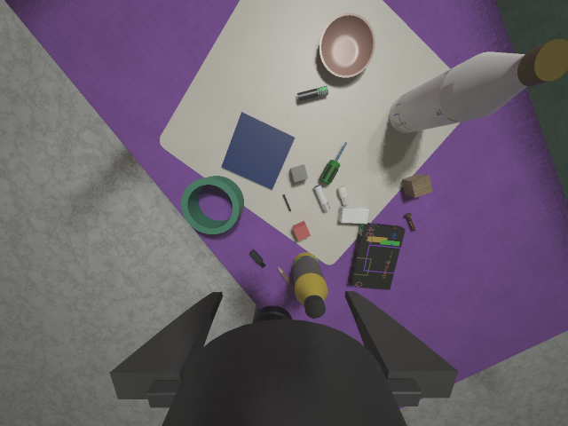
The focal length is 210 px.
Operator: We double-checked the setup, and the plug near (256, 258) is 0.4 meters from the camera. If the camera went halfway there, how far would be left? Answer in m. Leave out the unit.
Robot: 0.2
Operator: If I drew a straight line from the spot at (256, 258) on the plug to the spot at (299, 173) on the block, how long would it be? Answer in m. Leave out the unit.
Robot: 0.176
